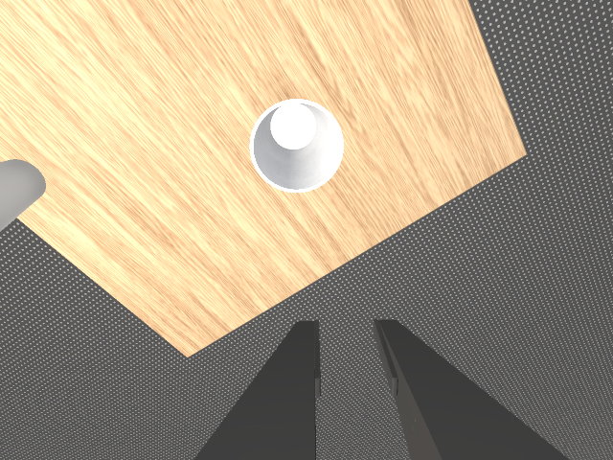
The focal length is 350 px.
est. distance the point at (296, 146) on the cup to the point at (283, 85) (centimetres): 6.2
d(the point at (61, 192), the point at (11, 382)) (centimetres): 163.4
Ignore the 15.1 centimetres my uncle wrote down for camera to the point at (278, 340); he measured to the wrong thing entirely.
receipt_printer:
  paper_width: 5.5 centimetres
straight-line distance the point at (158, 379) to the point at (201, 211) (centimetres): 142
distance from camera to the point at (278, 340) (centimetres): 149.8
